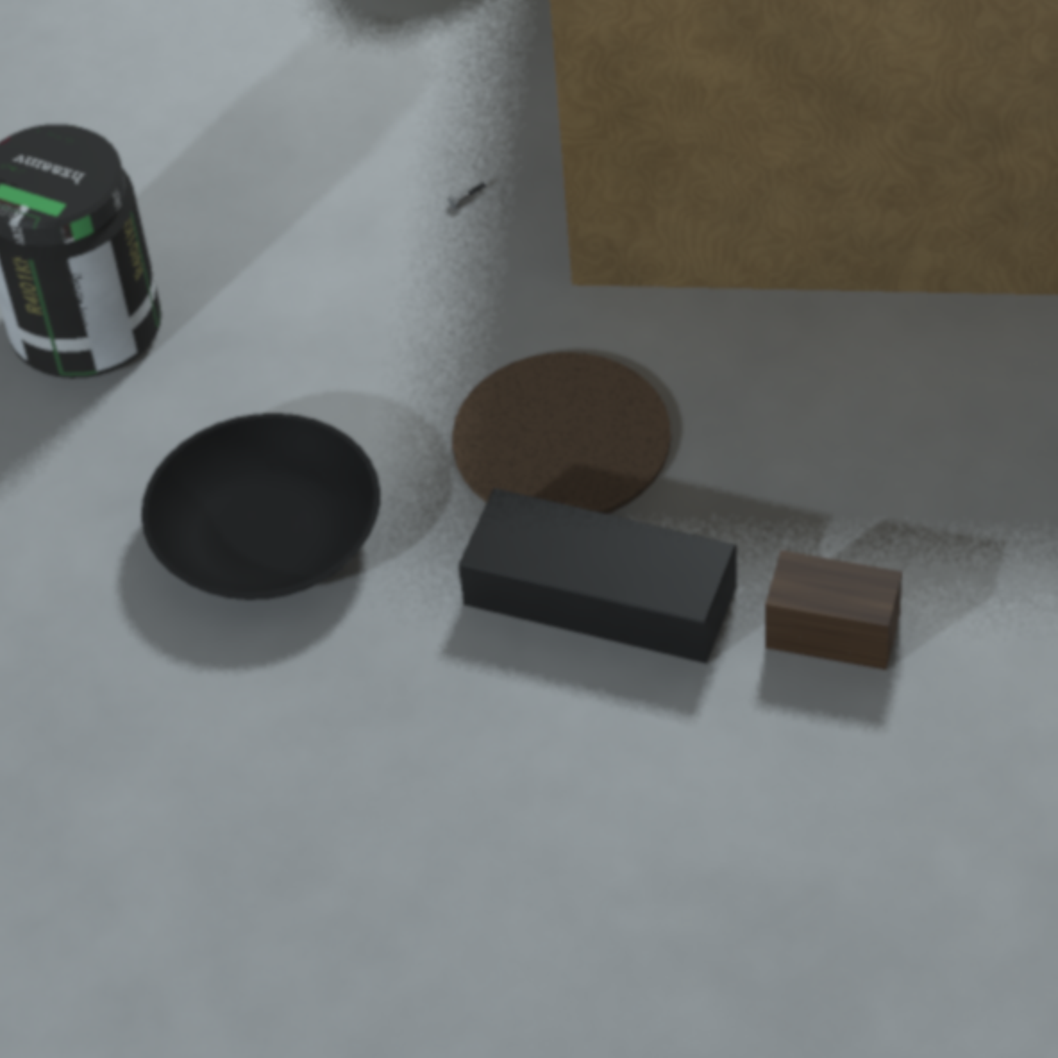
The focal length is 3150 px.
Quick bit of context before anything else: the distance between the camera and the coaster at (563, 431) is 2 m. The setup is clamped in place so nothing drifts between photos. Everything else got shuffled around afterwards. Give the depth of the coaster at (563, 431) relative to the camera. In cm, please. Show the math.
Distance from the camera = 200.0 cm, as given
Answer: 200.0 cm
